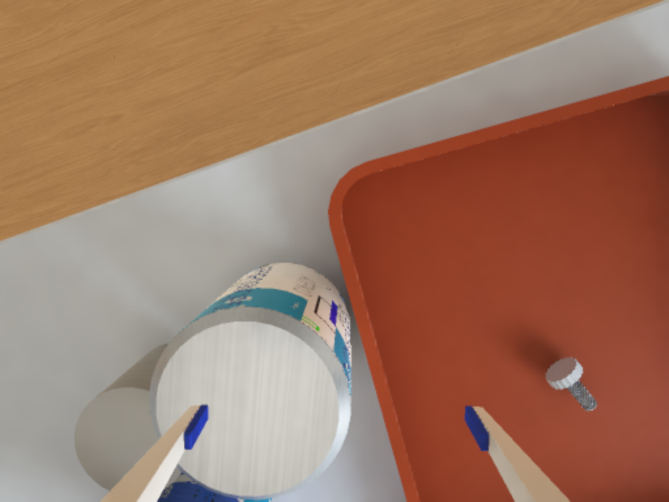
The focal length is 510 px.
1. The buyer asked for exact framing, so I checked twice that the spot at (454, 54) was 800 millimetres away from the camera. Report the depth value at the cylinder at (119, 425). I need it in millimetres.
Along the camera's viewing axis, the cylinder at (119, 425) is 205 millimetres out.
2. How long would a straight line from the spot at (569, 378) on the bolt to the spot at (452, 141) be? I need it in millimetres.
The spot at (569, 378) on the bolt and the spot at (452, 141) are 123 millimetres apart.
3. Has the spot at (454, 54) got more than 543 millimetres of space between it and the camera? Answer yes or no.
yes
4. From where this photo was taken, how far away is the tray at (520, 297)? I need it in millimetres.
The distance from the camera to the tray at (520, 297) is 249 millimetres.
